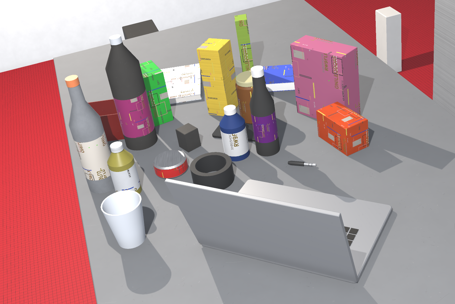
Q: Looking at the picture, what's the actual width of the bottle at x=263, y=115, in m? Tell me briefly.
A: It measures about 0.06 m.
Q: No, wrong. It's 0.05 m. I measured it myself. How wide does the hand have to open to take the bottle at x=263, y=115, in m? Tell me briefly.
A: 0.05 m
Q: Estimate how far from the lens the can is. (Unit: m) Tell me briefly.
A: The depth is 1.38 m.
